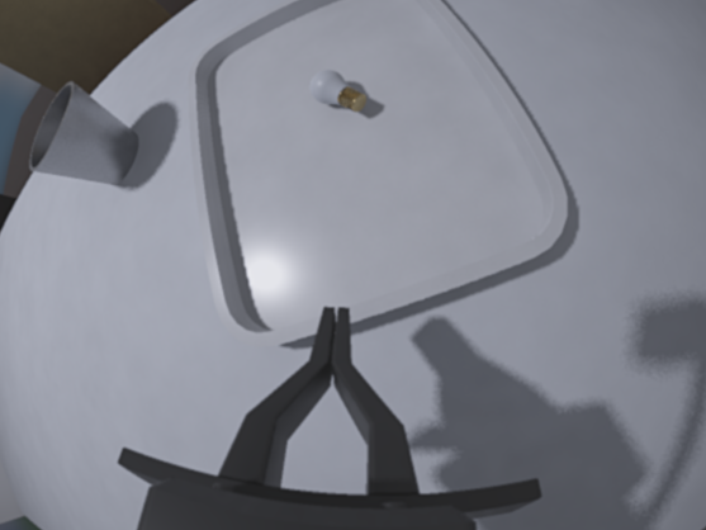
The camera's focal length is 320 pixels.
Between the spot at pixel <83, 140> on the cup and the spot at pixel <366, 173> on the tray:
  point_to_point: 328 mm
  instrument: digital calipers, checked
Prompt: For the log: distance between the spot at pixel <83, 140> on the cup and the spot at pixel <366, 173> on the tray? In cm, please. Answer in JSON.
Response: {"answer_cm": 32.8}

